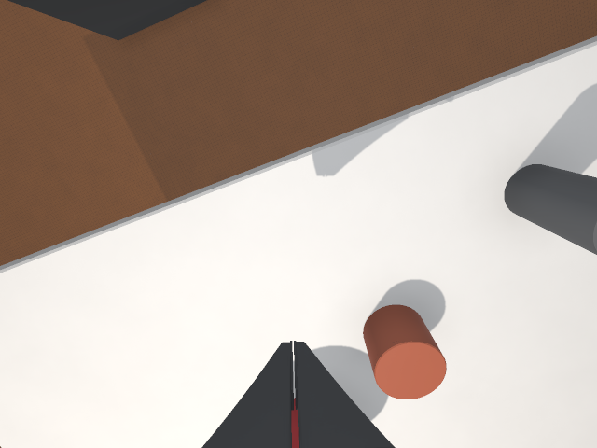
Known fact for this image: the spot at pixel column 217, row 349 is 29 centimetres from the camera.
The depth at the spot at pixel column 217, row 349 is 29 centimetres.
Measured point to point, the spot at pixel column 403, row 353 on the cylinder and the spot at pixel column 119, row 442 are 28 centimetres apart.
